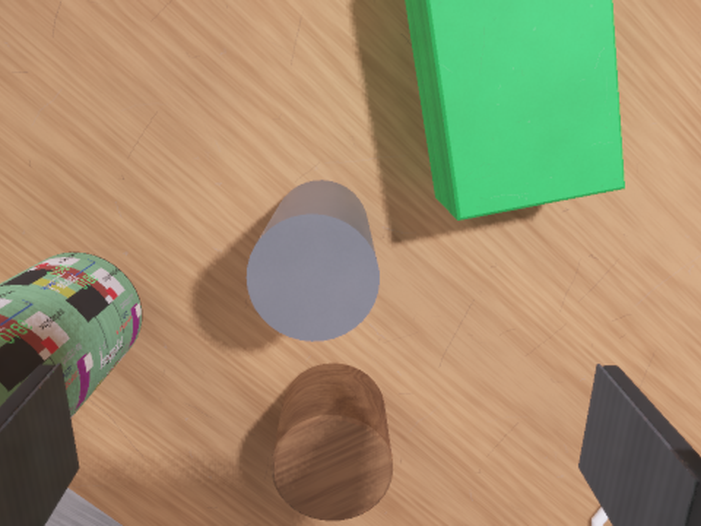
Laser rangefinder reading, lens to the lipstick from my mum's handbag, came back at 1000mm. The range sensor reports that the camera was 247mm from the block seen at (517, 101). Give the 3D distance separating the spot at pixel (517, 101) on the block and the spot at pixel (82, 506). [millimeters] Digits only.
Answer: 358
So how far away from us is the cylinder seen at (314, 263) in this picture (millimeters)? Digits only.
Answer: 231
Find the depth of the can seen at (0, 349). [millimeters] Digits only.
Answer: 216
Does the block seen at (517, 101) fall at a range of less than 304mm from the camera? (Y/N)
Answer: Y
